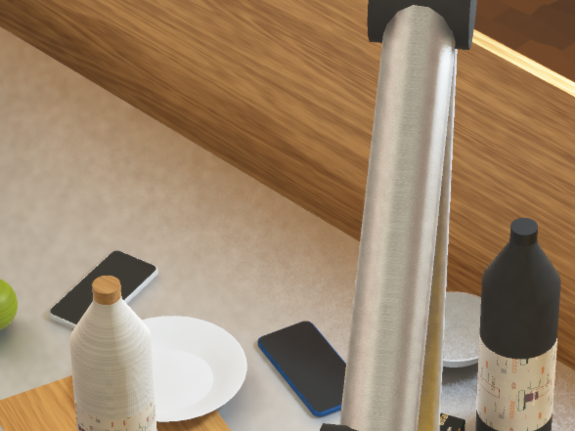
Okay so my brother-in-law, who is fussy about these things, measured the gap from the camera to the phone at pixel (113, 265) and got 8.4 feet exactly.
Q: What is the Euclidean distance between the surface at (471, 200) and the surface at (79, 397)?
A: Around 1.5 feet
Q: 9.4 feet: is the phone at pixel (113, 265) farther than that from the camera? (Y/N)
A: N
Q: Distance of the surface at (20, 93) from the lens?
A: Around 9.1 feet
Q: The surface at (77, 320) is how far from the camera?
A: Around 8.2 feet
